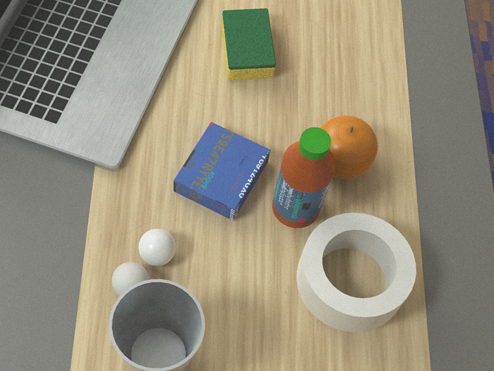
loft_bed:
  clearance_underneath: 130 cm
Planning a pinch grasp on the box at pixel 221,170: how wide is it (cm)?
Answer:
Approx. 8 cm.
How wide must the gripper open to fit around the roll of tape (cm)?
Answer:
Approx. 11.3 cm.
